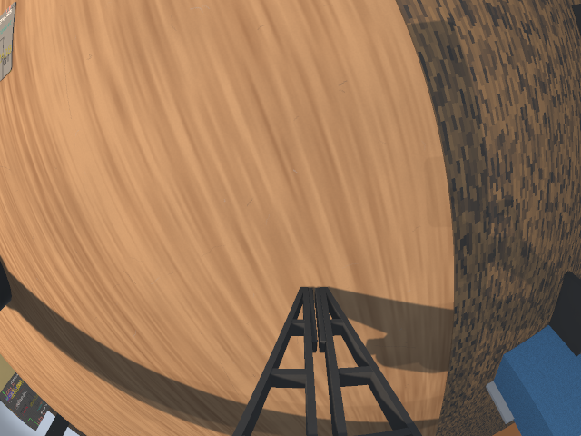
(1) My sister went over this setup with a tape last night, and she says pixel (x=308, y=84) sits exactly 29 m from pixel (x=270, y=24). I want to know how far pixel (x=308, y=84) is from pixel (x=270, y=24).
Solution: It looks closer to 29 millimeters, so I'd double-check that 29 m.
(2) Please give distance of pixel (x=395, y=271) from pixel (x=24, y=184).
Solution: About 221 millimeters.
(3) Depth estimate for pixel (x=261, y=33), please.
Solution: About 83 millimeters.
